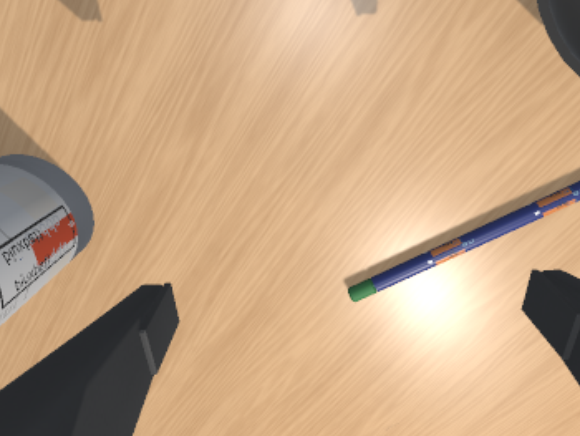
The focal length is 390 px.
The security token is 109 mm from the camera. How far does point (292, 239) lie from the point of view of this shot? approx. 188 mm
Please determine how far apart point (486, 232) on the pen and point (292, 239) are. approx. 89 mm
